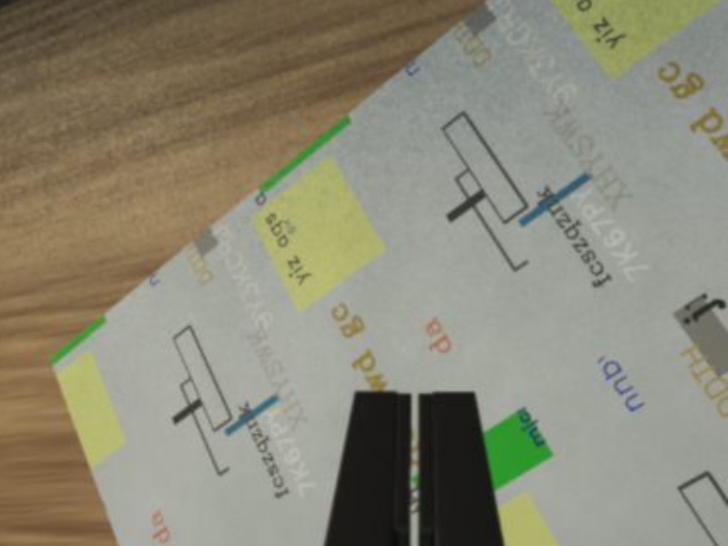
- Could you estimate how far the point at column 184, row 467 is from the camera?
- Estimated at 9.6 inches.
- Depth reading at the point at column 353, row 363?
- The depth is 8.6 inches.
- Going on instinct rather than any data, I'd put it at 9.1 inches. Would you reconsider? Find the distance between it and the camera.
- Looks like 8.6 inches.
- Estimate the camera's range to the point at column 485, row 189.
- Approximately 8.1 inches.
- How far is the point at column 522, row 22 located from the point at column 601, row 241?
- Straight line: 2.6 inches.
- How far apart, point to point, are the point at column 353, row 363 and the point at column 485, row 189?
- Around 2.5 inches.
